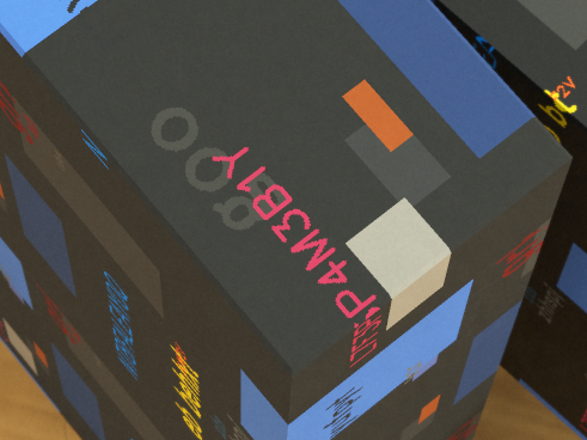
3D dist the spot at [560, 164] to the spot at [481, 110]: 1.5 cm
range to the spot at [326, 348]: 37.4 cm
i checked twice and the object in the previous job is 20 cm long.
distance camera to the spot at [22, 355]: 64.1 cm
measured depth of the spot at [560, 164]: 38.5 cm
